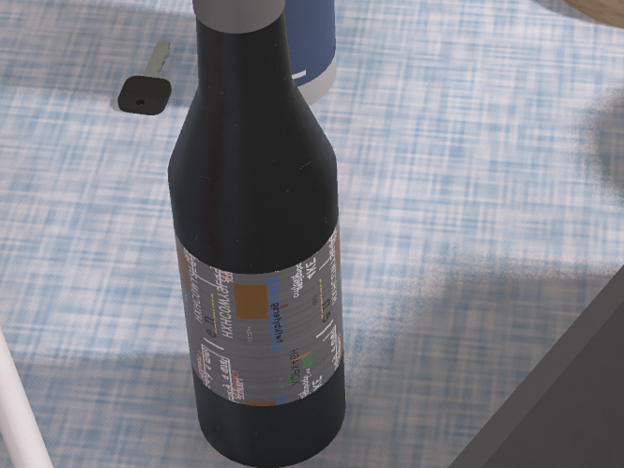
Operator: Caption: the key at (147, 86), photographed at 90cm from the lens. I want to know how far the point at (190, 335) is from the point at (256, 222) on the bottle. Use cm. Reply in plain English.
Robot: Straight line: 8.7 cm.
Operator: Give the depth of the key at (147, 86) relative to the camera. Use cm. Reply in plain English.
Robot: 90 cm, going by the figure you gave.
